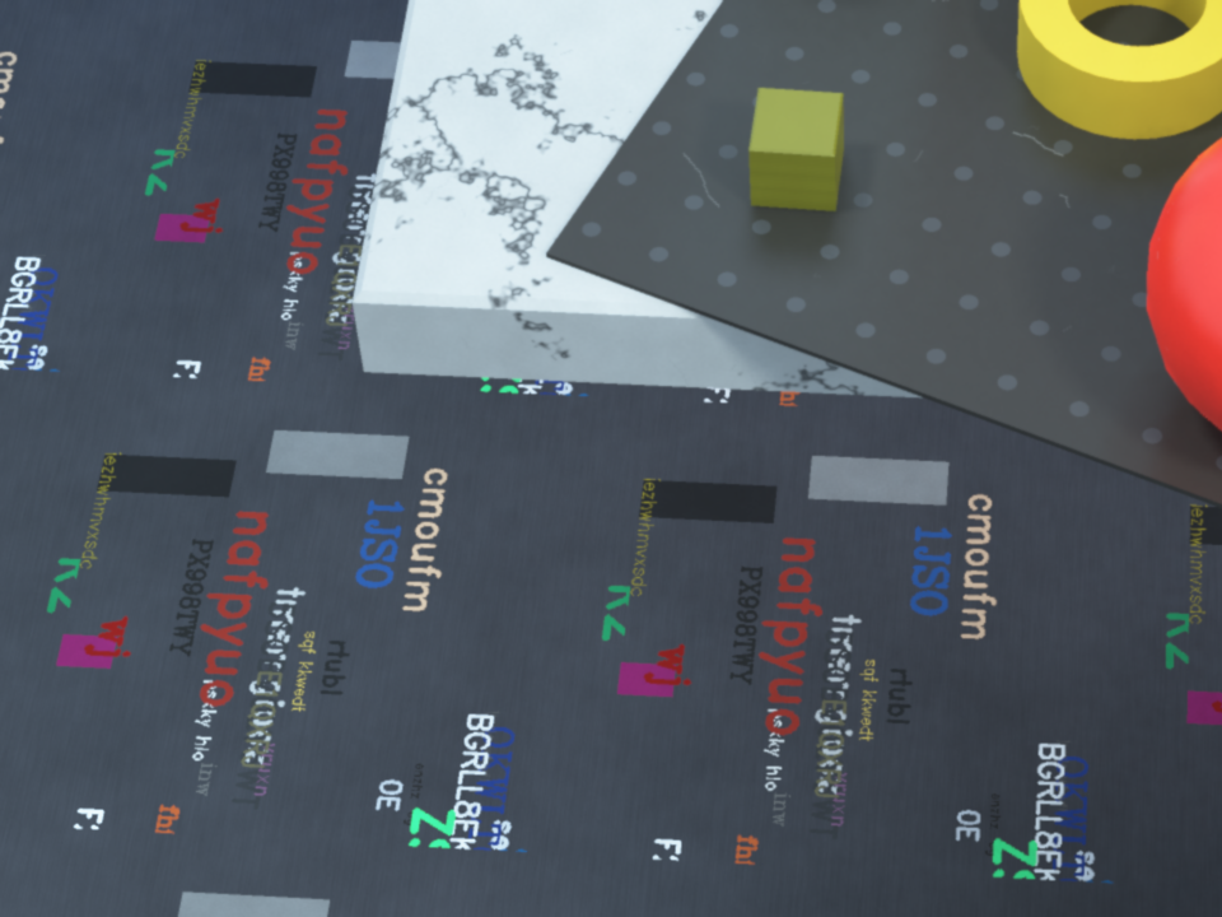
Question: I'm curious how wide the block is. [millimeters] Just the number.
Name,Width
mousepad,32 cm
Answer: 21

